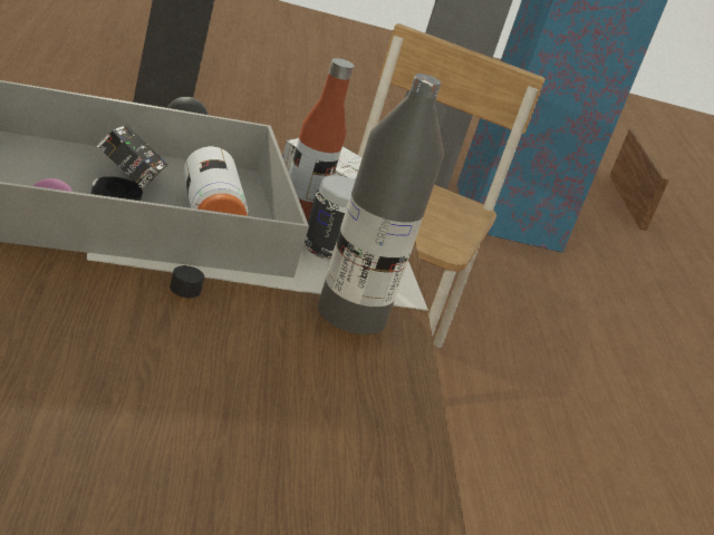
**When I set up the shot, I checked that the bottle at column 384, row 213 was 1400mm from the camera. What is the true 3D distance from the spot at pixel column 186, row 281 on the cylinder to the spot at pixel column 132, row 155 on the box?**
Straight line: 266mm.

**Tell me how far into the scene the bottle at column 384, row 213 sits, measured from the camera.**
That's given as 1400mm.

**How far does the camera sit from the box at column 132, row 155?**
1602mm.

